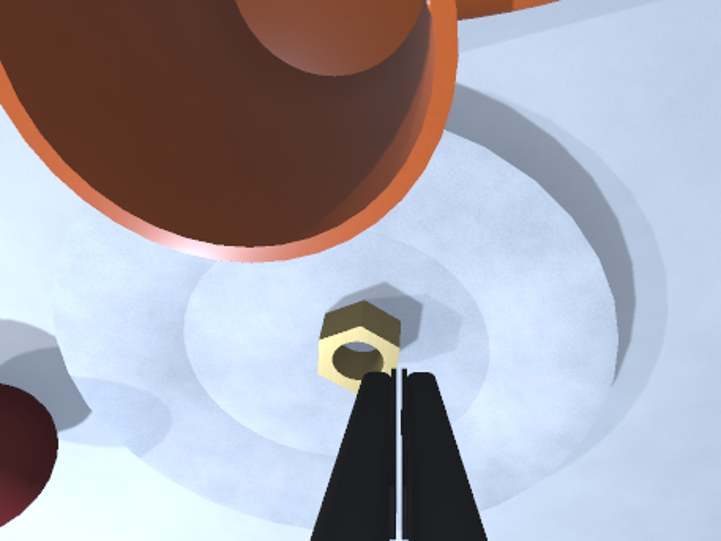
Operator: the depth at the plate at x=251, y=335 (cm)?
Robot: about 24.4 cm
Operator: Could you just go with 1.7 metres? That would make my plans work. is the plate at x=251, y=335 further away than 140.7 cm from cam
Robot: nope
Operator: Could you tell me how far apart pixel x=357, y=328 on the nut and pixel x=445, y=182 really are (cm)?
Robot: about 6.7 cm
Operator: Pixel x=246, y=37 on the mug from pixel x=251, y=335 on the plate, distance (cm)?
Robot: about 12.6 cm
